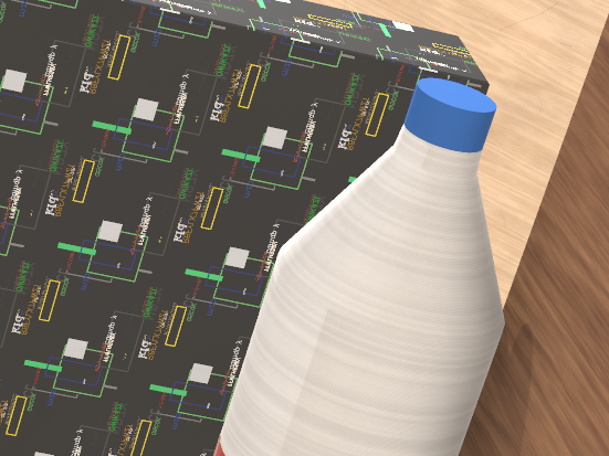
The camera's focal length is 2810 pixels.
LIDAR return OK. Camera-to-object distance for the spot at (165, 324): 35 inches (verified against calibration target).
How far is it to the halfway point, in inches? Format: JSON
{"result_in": 17.5}
